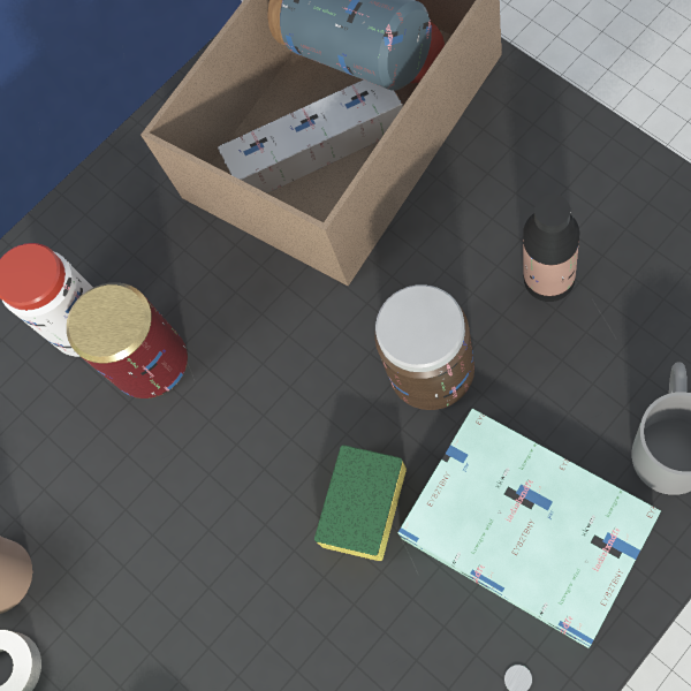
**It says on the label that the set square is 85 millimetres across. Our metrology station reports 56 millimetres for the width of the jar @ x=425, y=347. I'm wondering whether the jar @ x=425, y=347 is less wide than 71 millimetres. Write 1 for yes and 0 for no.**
1

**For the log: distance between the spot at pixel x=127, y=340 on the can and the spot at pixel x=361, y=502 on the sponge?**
177 millimetres

